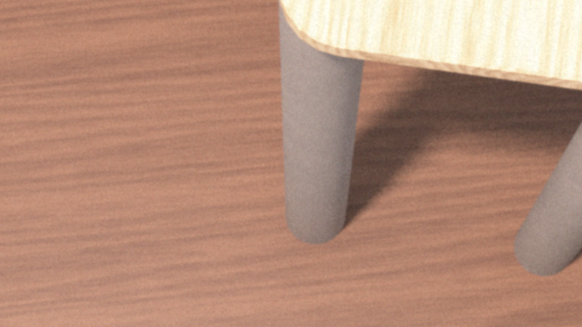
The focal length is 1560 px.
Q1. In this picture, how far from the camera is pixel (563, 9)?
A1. 38.8 cm

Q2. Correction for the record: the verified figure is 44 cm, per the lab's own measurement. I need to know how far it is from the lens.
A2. 44 cm

